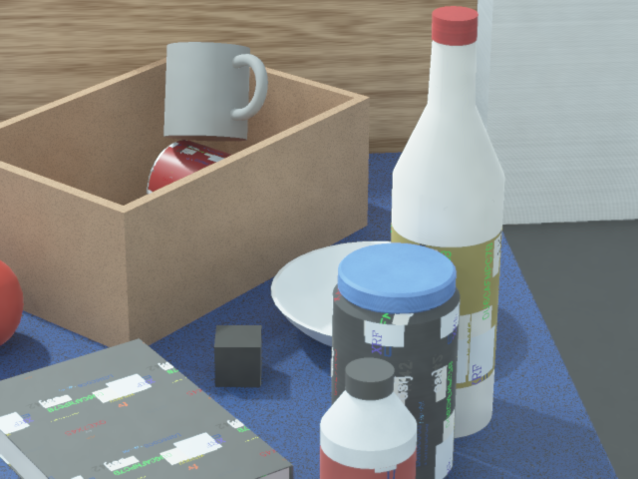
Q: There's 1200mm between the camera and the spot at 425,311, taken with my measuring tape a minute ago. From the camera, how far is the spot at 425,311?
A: From what you told me, 1200mm.
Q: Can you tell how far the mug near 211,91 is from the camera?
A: That's 1560mm.
